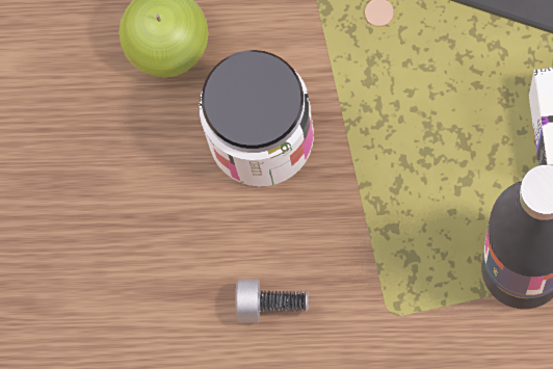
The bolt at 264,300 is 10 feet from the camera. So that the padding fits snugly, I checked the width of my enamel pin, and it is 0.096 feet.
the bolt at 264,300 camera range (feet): 10
